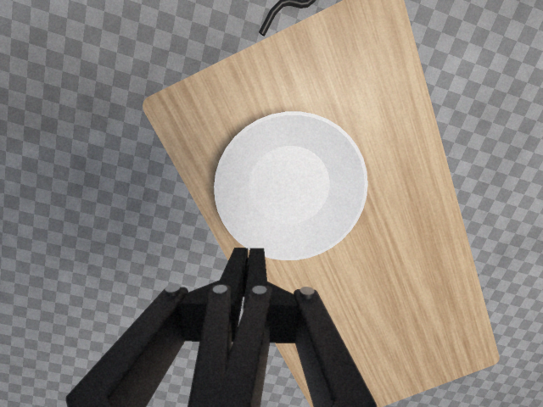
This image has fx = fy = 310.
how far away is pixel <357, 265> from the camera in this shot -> Estimated at 33.5cm.
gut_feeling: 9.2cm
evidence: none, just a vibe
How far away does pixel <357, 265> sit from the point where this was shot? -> That's 33.5cm.
